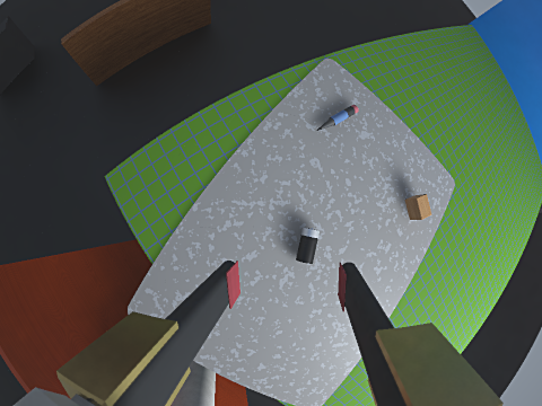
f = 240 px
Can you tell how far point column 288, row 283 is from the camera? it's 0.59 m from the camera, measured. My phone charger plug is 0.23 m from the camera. 0.59 m
